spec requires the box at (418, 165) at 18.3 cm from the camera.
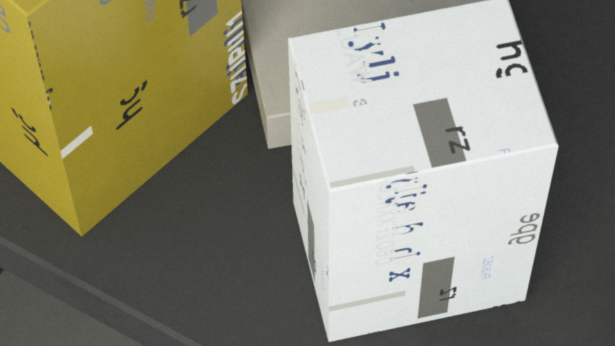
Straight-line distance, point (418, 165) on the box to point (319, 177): 3.7 cm.
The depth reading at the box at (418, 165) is 60.5 cm.
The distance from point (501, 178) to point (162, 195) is 17.2 cm.
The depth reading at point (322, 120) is 61.4 cm.
